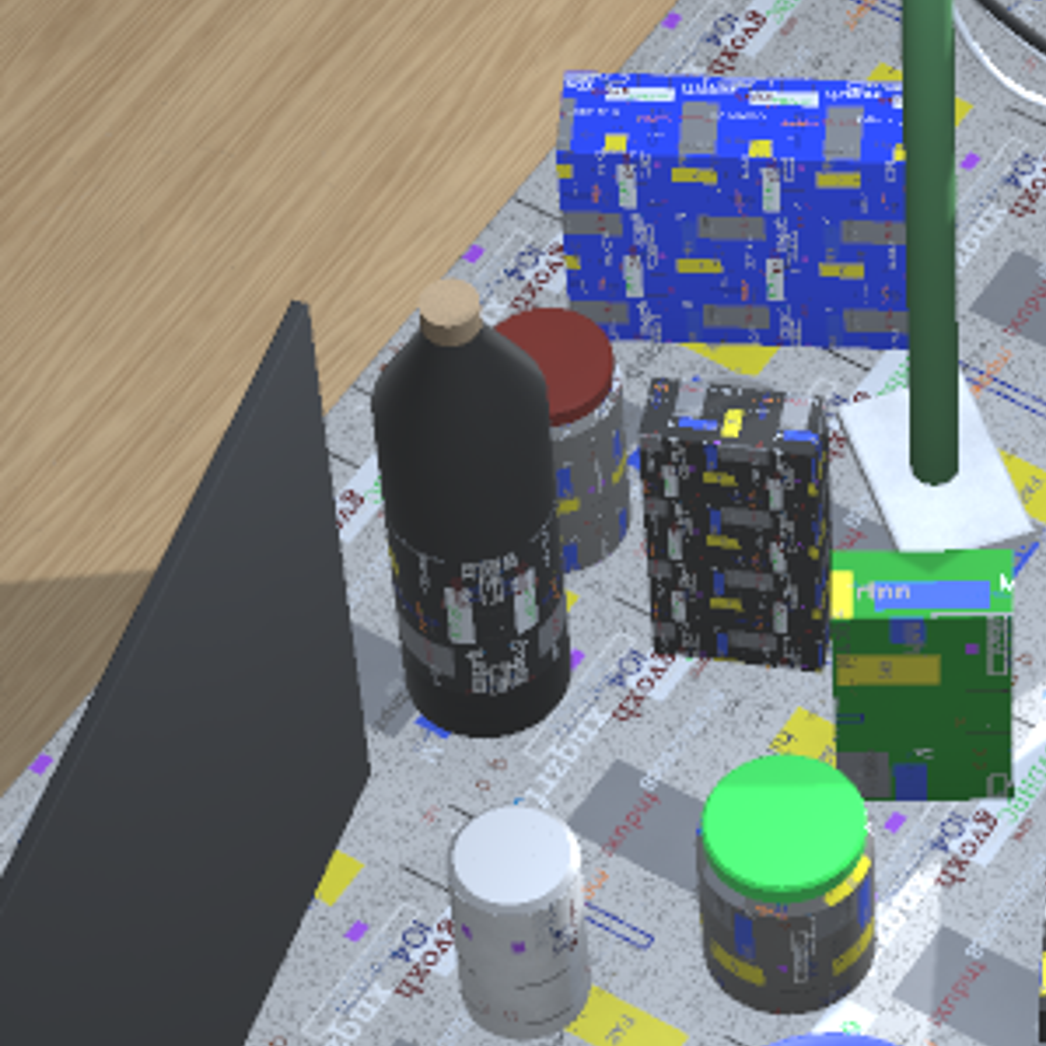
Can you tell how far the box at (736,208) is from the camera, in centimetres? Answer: Around 358 centimetres.
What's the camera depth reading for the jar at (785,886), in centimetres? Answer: It's 331 centimetres away.
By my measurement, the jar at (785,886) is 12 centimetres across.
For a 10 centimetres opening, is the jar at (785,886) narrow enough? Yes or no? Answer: No
